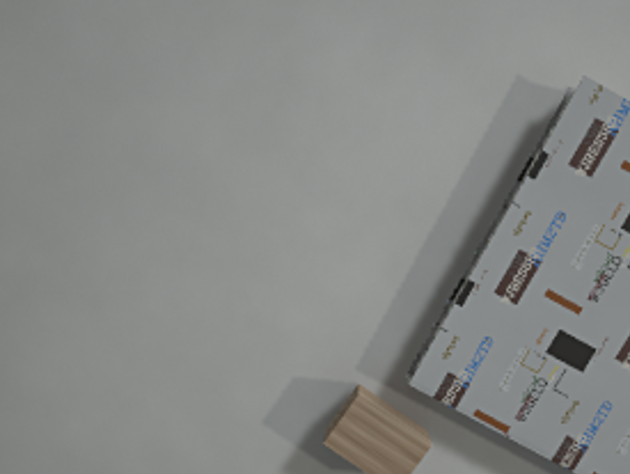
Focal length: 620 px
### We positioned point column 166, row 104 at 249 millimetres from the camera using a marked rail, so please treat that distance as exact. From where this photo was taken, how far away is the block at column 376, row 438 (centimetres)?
22.1 centimetres

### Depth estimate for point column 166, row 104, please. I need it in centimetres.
24.9 centimetres

